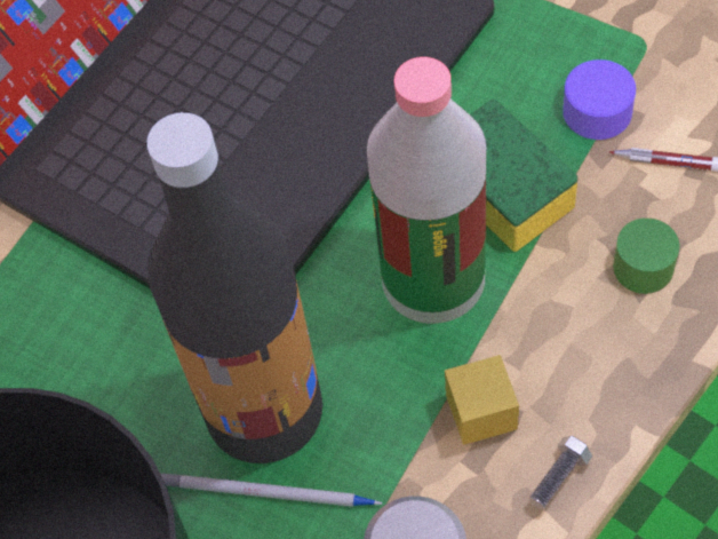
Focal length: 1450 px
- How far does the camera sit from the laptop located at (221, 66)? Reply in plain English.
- Relative to the camera, the laptop located at (221, 66) sits at a depth of 41.2 inches.
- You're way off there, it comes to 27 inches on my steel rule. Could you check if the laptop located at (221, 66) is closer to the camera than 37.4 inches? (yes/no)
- yes
